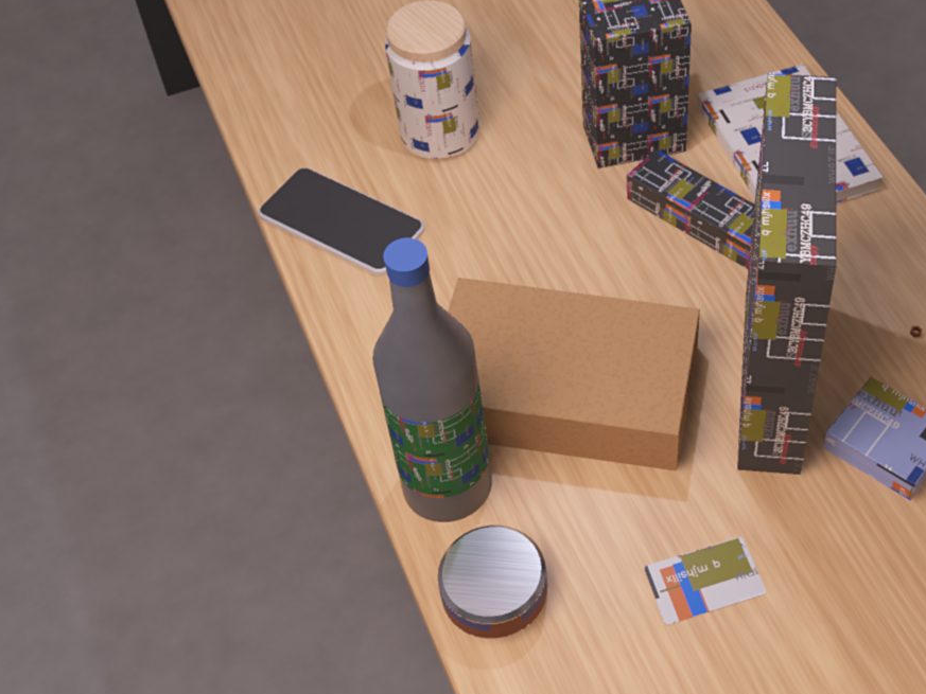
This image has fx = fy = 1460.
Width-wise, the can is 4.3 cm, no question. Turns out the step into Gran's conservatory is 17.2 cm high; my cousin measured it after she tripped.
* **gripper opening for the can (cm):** 4.3
